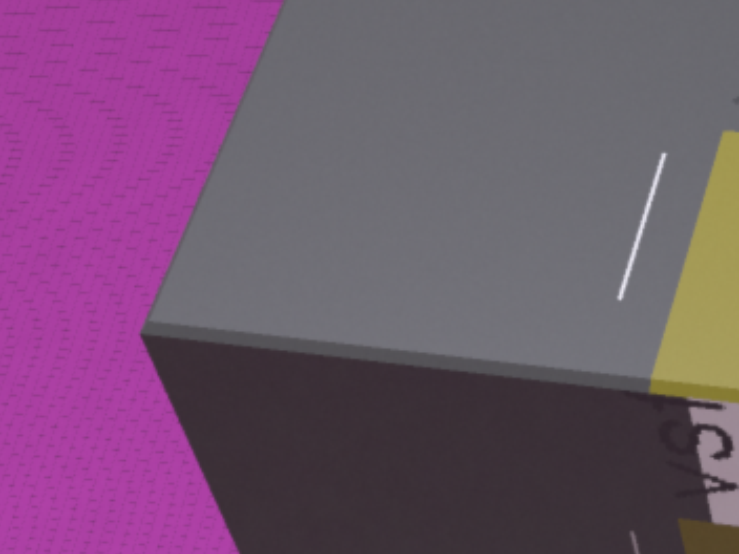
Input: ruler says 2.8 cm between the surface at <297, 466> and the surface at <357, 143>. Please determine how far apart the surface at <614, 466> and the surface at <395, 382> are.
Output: 1.9 cm
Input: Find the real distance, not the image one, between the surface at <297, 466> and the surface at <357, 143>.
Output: 2.8 cm
